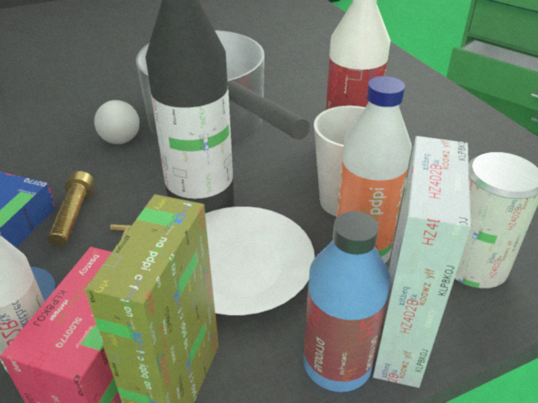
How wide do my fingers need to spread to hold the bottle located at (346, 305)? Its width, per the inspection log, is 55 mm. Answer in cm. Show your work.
Physical size ≈ 5.5 cm (given)
Answer: 5.5 cm
